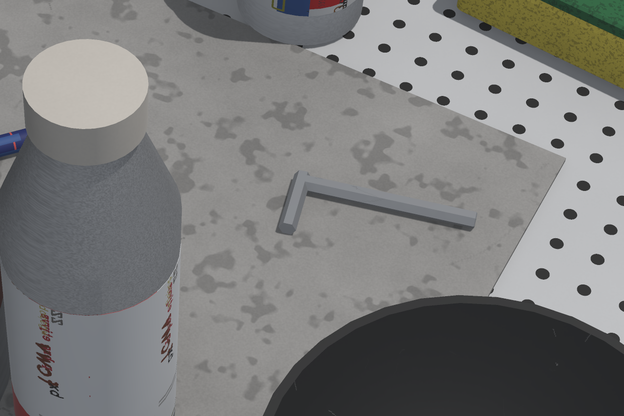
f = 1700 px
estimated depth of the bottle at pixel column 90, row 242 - 42.1 cm
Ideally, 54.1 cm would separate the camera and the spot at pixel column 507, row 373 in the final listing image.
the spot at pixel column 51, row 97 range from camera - 40.3 cm
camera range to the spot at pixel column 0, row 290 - 49.5 cm
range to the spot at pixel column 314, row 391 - 50 cm
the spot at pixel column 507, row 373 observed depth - 52.2 cm
